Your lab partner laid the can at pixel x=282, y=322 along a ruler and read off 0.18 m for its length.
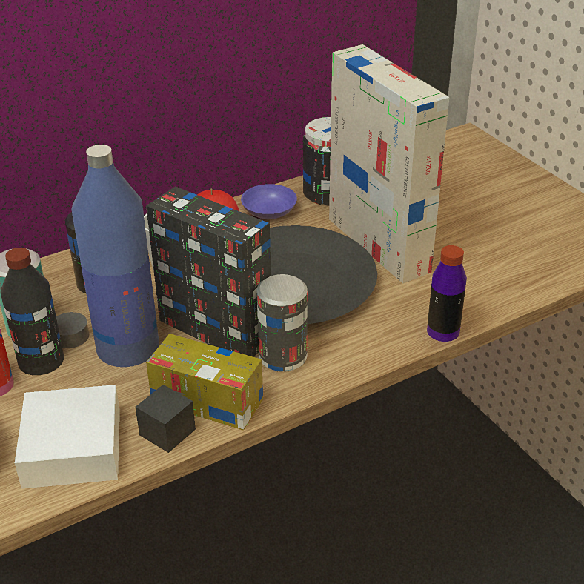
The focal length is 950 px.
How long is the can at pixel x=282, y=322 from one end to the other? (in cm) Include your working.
Real span ~ 18.0 cm (as stated)
No estimate is needed, so the answer is 18.0 cm.
